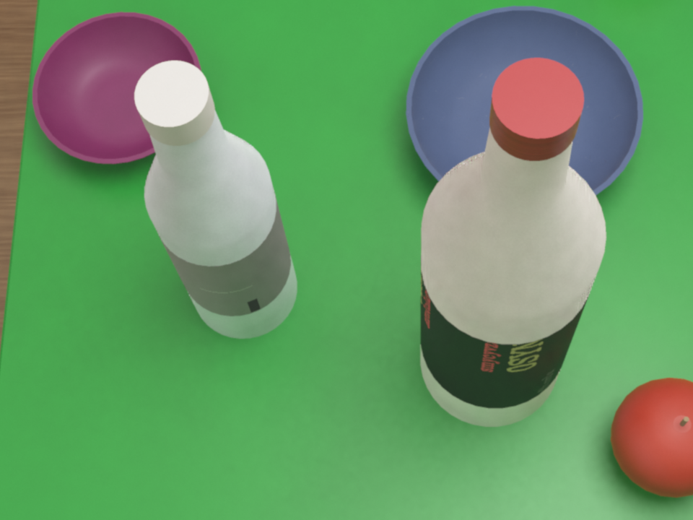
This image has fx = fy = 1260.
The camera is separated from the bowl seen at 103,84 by 76.6 cm.
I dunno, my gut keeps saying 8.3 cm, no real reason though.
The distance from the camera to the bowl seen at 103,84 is 76.6 cm.
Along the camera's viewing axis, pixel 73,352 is 71 cm out.
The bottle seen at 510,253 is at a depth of 48.3 cm.
